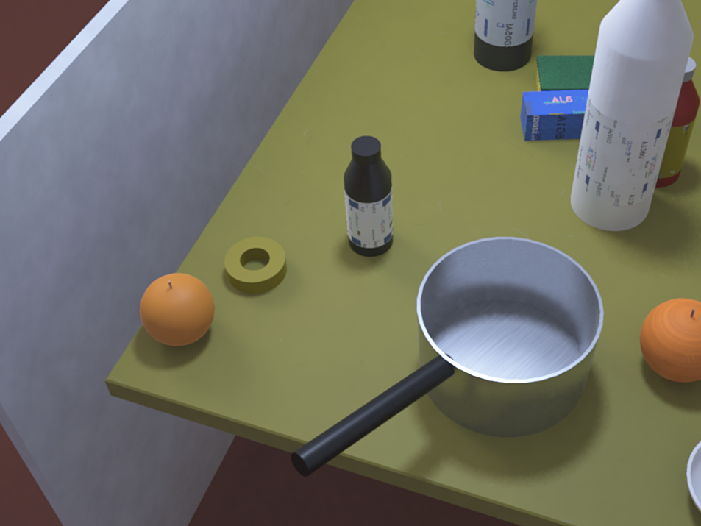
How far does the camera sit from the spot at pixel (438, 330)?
38.8 inches
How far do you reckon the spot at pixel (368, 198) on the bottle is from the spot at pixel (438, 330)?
6 inches
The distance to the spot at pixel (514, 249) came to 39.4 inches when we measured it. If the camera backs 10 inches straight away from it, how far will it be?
49.4 inches
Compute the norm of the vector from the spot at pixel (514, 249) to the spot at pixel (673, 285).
8.1 inches
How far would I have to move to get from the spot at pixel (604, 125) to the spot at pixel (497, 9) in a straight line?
12 inches
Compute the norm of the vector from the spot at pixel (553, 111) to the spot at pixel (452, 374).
17.7 inches
